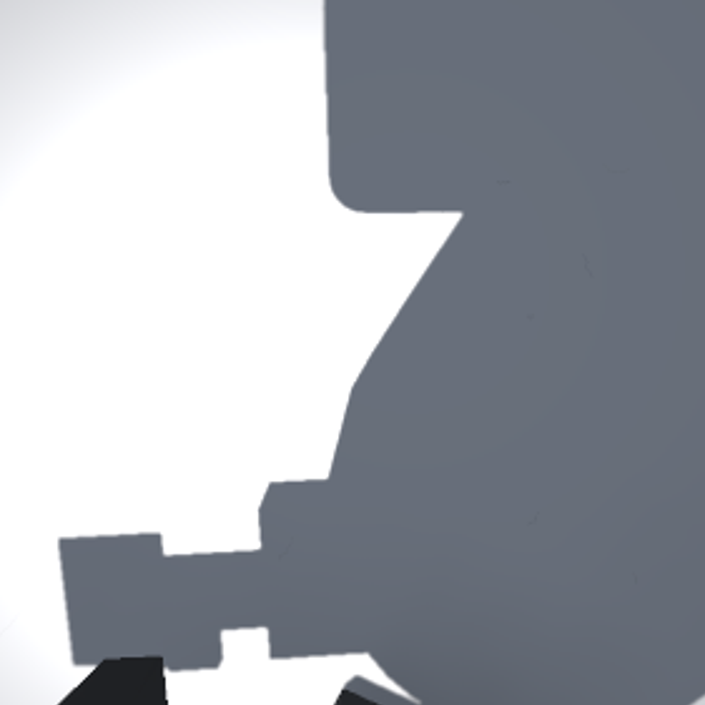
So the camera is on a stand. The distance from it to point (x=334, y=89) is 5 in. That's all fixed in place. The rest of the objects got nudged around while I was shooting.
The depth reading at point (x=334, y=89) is 5 in.
